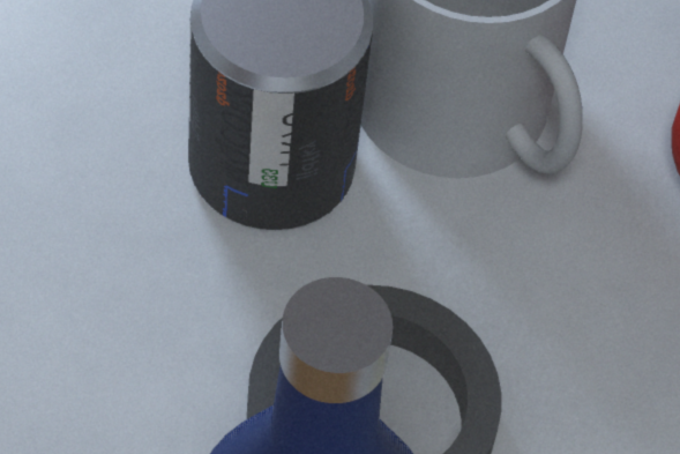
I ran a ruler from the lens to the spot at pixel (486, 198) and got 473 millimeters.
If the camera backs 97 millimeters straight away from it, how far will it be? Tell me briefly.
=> That comes to 570 millimeters.
